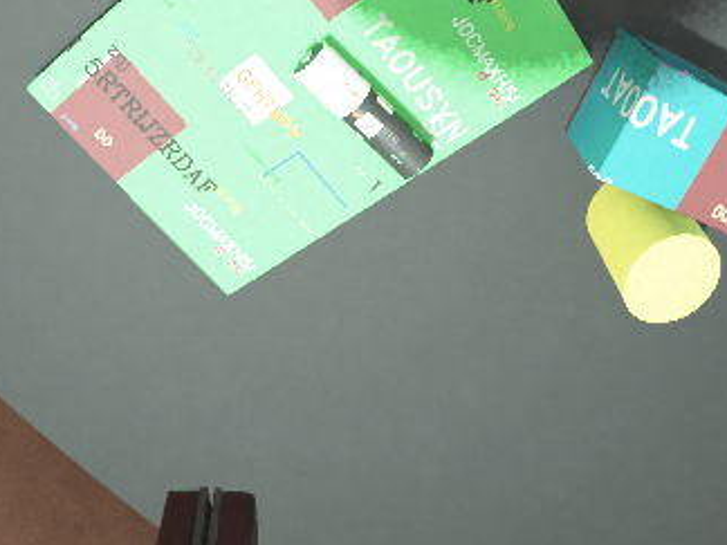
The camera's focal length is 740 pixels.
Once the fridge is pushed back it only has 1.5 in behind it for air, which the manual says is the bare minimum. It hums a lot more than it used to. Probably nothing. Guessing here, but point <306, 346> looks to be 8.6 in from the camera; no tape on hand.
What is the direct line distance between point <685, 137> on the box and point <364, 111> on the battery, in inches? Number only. 5.2
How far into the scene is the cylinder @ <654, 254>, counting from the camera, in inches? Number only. 11.7
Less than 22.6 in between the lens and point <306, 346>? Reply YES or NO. YES
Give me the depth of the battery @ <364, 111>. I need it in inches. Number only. 11.2
